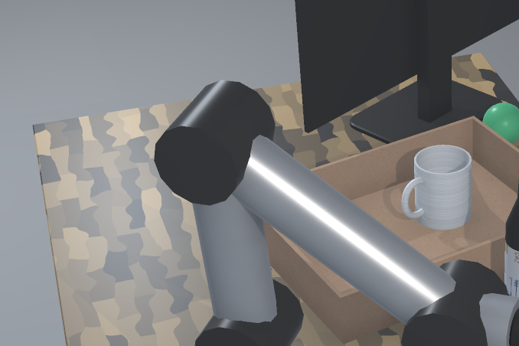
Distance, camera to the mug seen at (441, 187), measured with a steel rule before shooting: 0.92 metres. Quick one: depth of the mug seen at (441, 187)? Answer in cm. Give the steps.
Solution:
Distance ≈ 92.0 cm (from the question)
Answer: 92.0 cm
